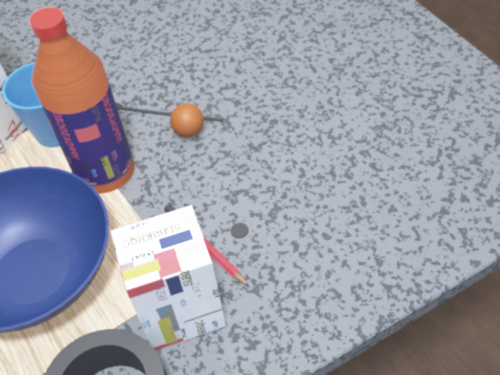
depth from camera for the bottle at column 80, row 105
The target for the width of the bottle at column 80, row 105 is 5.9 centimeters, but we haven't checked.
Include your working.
True span ≈ 6.7 cm
Opposite edges: (46, 113), (109, 85)
Span in the image = √((109 − 46)² + (113 − 85)²) = 69 px
Focal length ≈ 650 px
Distance from the camera = focal length × true span / span in the image = 650 × 6.7 / 69 = 63.1 cm
